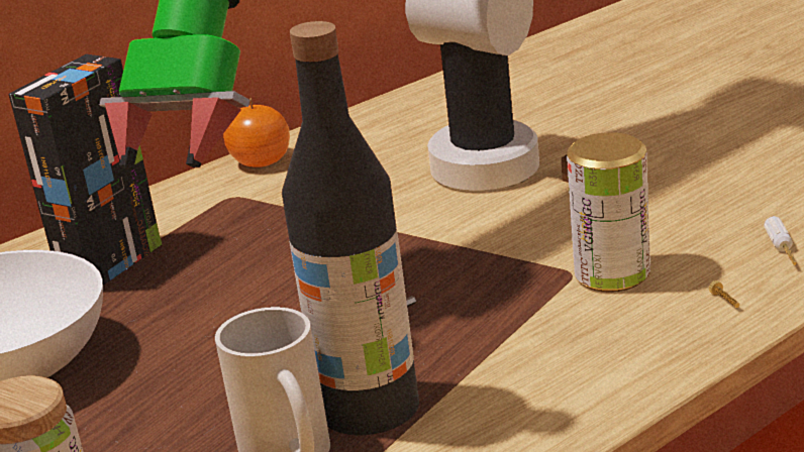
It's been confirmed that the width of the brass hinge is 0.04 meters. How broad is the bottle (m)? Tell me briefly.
Around 0.074 meters across.
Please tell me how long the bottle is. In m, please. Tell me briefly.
It measures roughly 0.306 meters.
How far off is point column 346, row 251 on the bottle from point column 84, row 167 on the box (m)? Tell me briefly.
That's roughly 0.373 meters.
